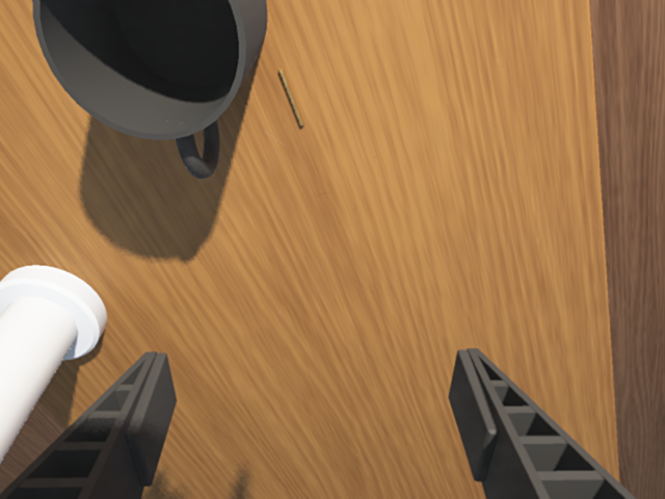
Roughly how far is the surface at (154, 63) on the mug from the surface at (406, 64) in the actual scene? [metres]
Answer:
Approximately 0.157 meters.
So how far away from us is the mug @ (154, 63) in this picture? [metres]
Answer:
0.298 meters.
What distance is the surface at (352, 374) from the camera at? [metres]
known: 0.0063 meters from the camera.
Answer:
I think there's been a mix-up: it looks like 0.456 meters, not 0.0063 meters.
